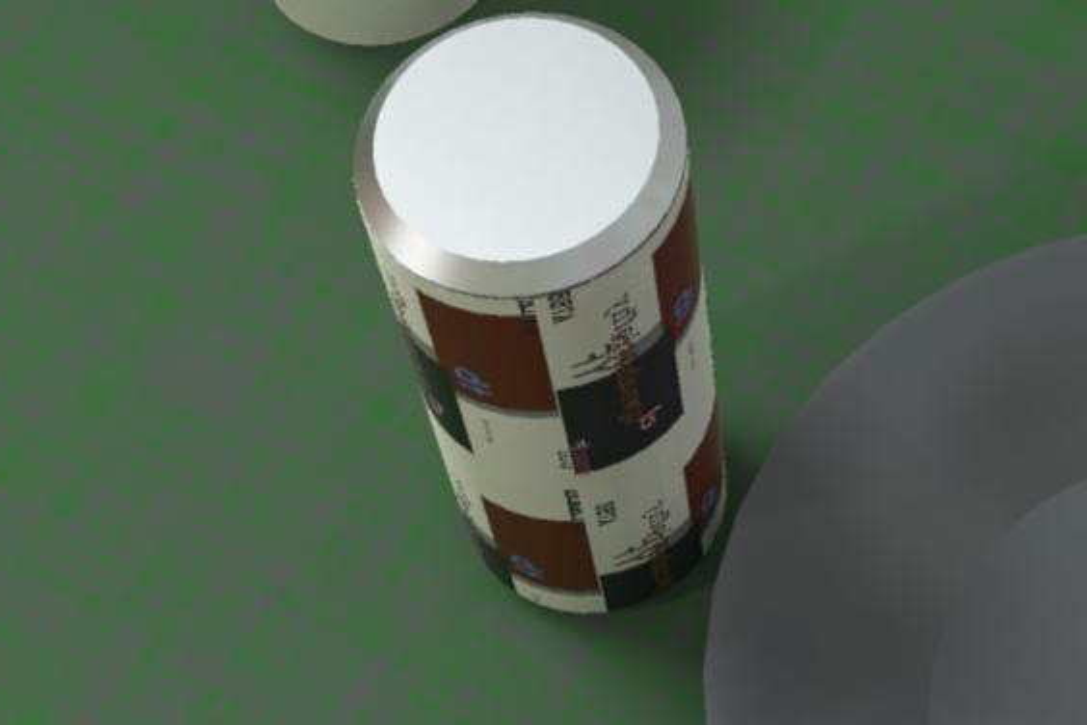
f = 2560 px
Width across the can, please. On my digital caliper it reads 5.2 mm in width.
It looks closer to 5.2 cm, so I'd double-check that 5.2 mm.
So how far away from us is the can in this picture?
39.5 cm
